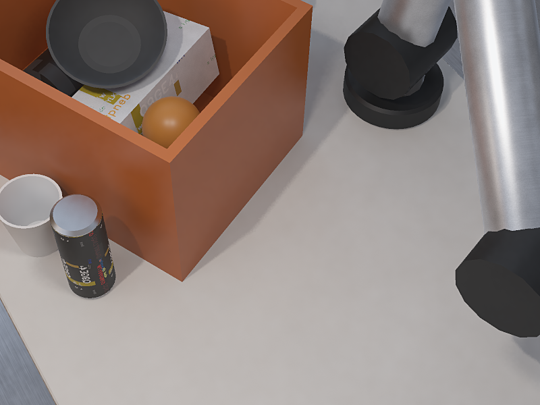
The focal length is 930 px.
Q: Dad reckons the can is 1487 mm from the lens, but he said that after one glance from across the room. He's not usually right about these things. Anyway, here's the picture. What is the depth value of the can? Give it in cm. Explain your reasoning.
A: Physical size ≈ 5.0 cm
Opposite edges: (59, 252), (107, 240)
Size in the image = √((107 − 59)² + (252 − 240)²) = 49 px
Depth = focal length × physical size / size in the image = 930 × 5.0 / 49 = 94.9 cm
